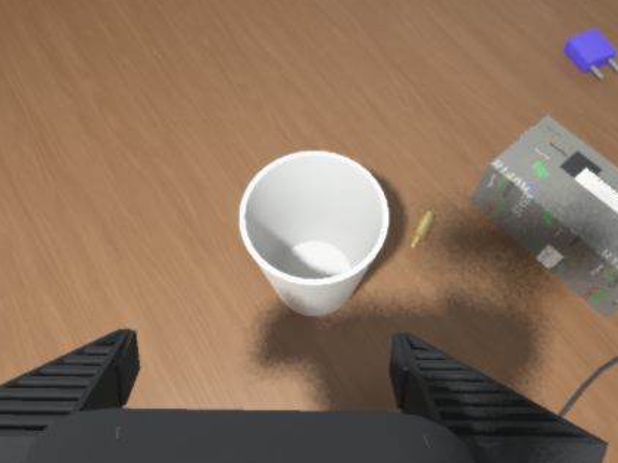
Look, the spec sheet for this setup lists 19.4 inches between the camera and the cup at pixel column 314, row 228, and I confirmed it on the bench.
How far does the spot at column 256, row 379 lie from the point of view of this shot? 18.3 inches.
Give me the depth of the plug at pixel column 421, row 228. 19.9 inches.
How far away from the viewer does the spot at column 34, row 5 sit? 25.6 inches.
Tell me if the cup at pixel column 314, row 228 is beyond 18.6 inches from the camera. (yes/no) Yes.
